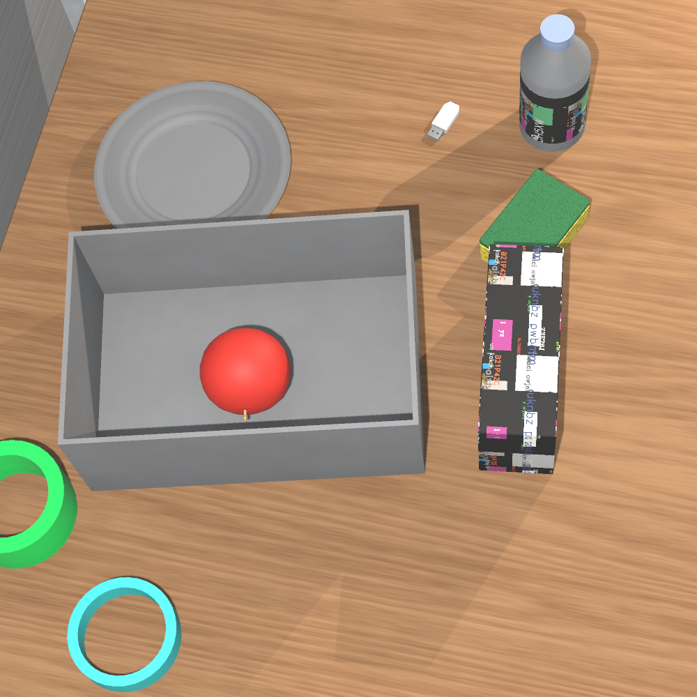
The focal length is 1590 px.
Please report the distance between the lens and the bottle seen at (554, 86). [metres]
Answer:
1.42 m
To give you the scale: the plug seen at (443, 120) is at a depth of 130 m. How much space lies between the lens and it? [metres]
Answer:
Roughly 1.54 m. The 130 m figure must have the wrong number or unit.
